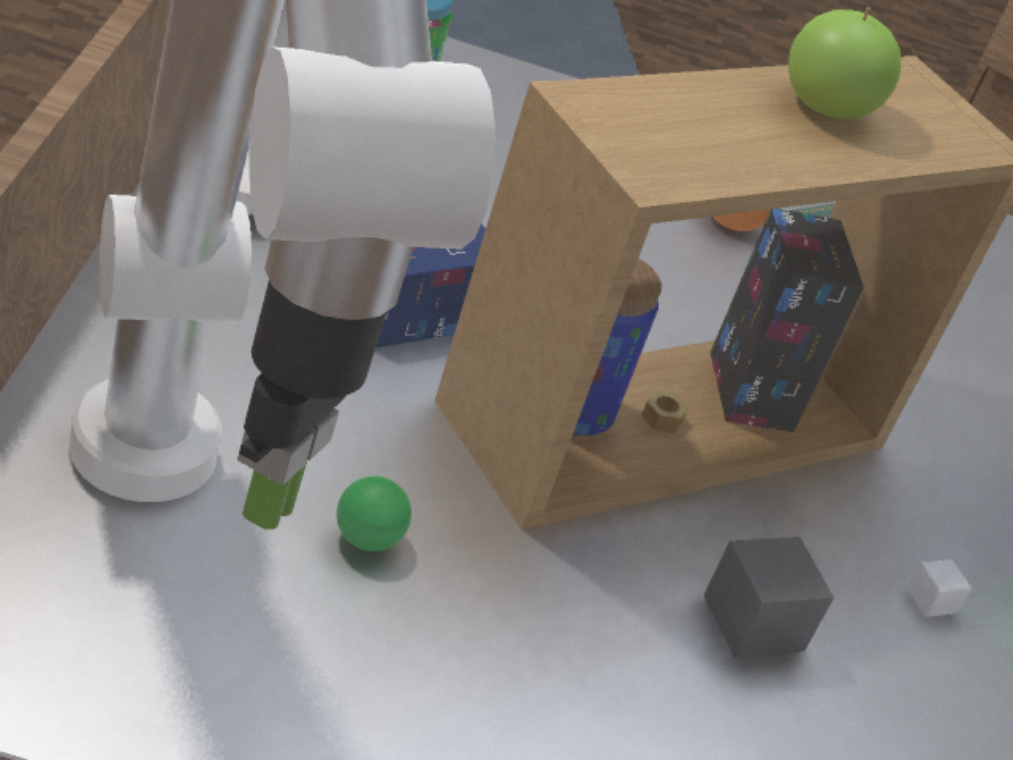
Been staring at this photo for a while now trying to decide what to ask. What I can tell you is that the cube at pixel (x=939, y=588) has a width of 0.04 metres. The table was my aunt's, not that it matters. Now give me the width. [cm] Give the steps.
Real span = 4.0 cm, as given
Answer: 4.0 cm
